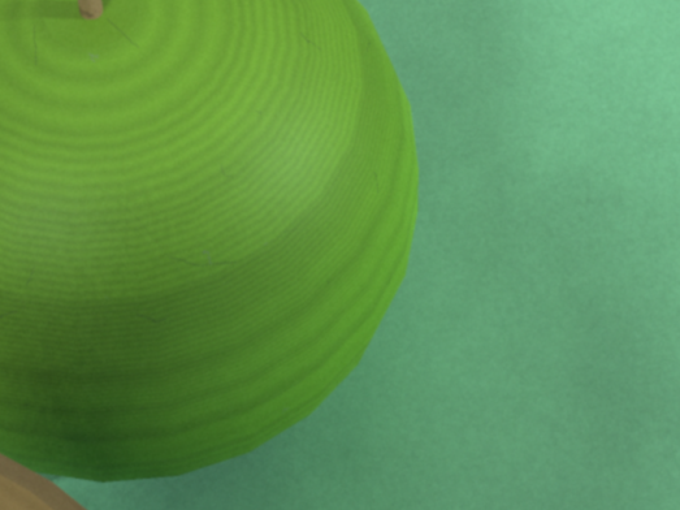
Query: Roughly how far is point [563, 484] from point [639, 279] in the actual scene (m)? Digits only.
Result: 0.032
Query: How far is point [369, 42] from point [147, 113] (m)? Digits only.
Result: 0.033
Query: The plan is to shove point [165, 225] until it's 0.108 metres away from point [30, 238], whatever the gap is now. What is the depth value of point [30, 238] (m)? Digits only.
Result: 0.253
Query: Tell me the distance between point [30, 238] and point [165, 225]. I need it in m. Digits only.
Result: 0.014
